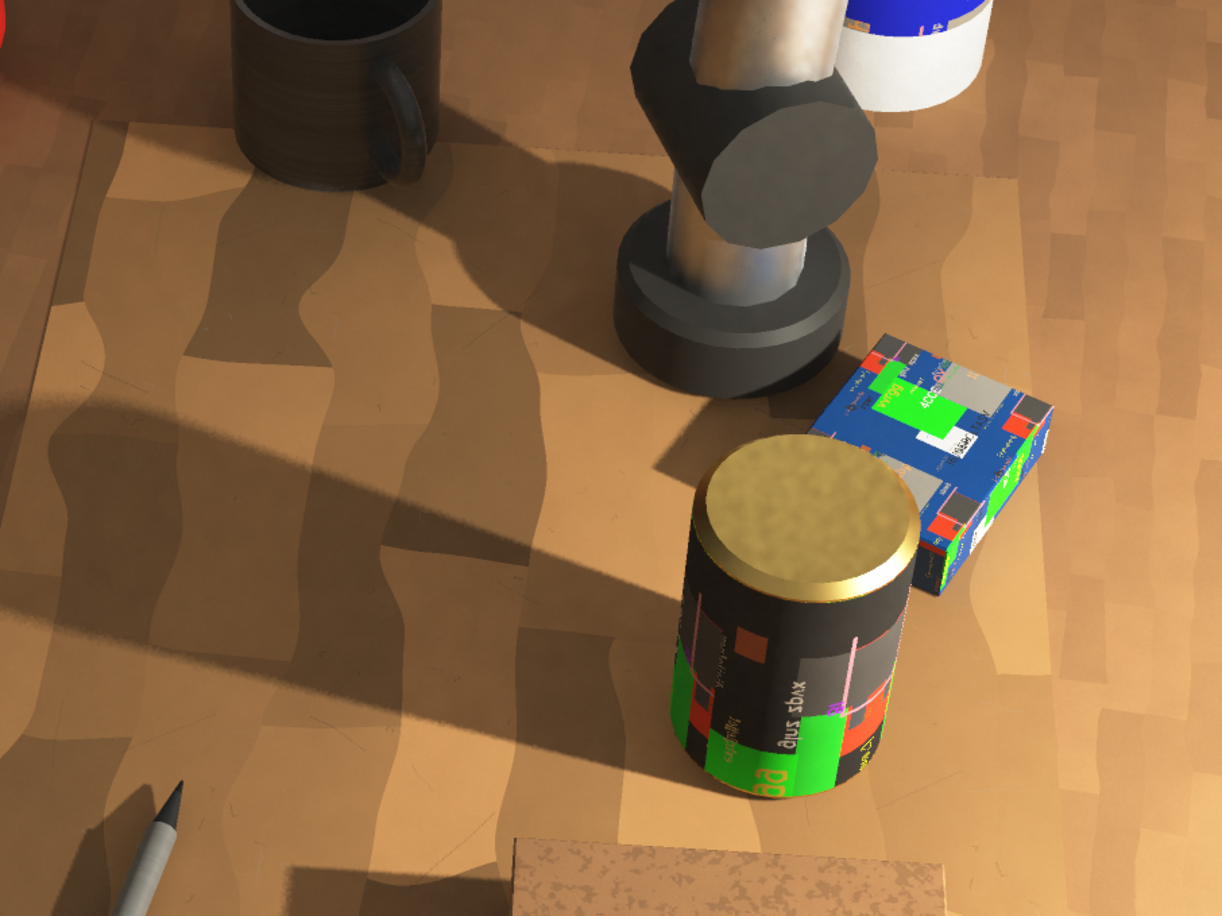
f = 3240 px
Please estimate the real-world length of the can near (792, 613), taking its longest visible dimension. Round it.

roughly 13 centimetres

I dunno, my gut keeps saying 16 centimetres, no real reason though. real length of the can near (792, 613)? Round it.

roughly 13 centimetres

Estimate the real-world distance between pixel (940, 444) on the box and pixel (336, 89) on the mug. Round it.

roughly 28 centimetres

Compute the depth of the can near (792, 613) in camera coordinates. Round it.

roughly 103 centimetres

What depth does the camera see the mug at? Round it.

roughly 128 centimetres

